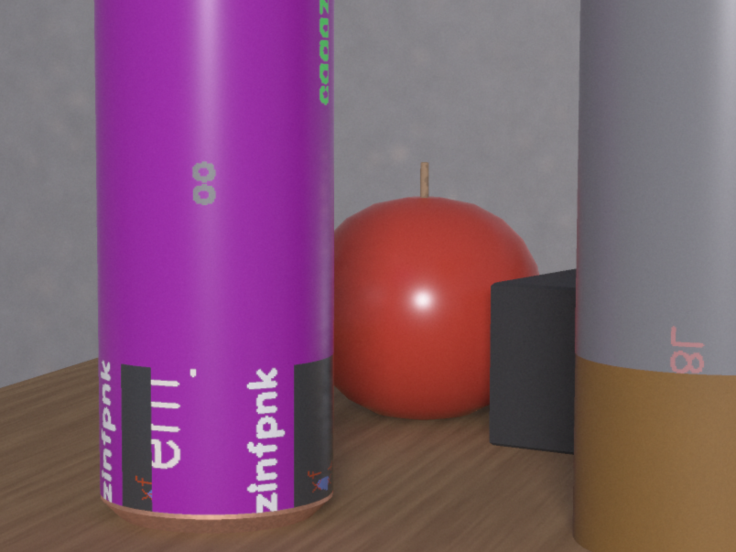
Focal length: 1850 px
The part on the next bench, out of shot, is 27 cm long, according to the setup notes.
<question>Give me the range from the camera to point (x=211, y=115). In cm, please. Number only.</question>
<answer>39</answer>
